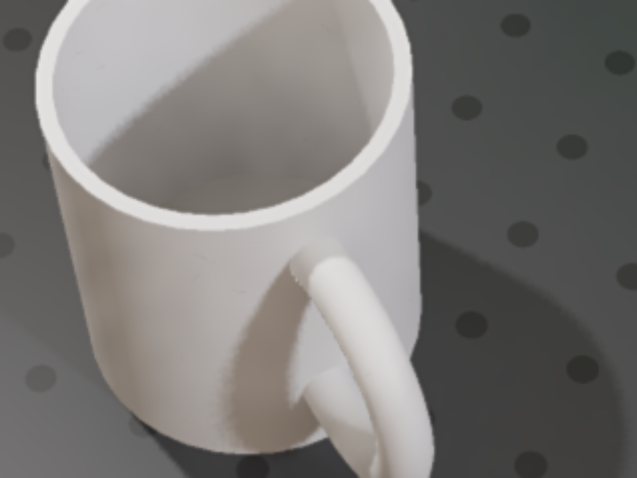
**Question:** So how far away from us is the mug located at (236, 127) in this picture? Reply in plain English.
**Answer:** Its depth is about 55.1 cm.

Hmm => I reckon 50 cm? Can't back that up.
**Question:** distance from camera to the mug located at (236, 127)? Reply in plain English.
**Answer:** The depth is 55.1 cm.

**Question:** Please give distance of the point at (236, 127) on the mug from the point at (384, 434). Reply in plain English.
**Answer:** Somewhere around 10.1 cm.

